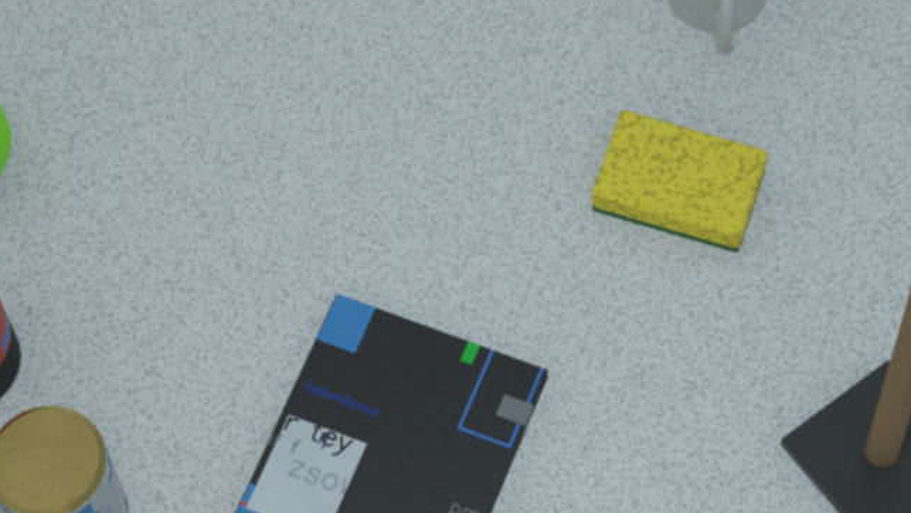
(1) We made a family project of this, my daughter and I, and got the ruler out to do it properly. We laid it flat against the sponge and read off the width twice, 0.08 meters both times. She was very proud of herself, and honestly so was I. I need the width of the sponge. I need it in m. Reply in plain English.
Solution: The sponge measures 0.08 meters across.
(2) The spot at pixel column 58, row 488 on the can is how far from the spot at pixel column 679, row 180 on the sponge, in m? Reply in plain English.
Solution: In the real scene, the spot at pixel column 679, row 180 on the sponge and the spot at pixel column 58, row 488 on the can are separated by 0.51 meters, point to point.
